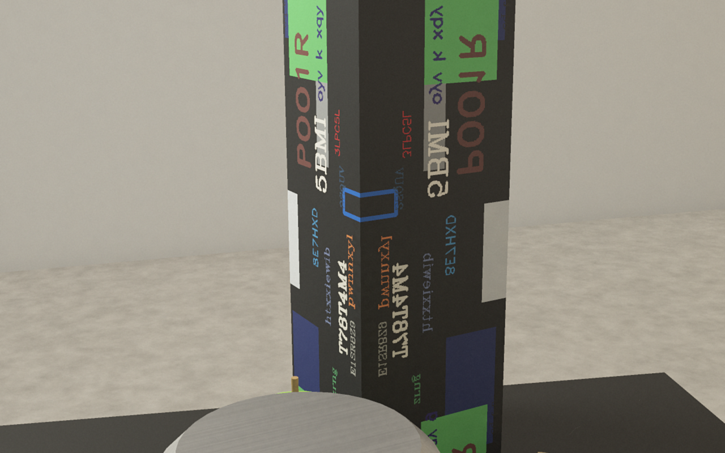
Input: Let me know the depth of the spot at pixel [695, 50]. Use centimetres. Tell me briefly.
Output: The camera is 345.8 cm from the spot at pixel [695, 50].
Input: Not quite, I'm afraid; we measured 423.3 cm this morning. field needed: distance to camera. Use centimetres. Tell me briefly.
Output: The stated value is 423.3 cm.
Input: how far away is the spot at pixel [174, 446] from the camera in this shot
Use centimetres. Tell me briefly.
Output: The depth is 22.1 cm.
